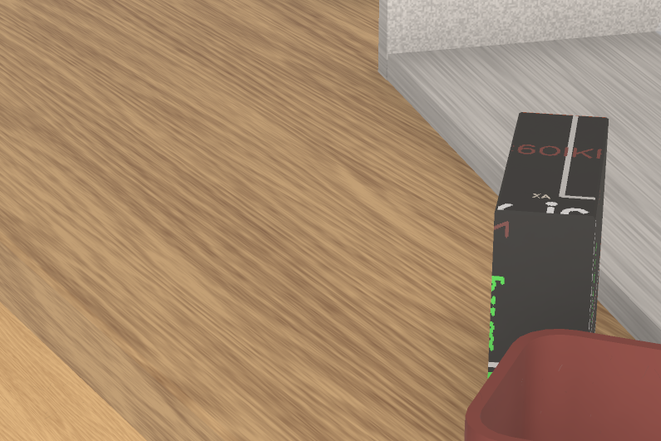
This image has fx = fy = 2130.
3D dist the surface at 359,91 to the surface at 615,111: 119 mm
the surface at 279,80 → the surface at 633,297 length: 281 mm
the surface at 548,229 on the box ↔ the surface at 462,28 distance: 349 mm
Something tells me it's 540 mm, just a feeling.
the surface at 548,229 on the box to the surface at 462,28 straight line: 349 mm
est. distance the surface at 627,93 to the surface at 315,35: 174 mm
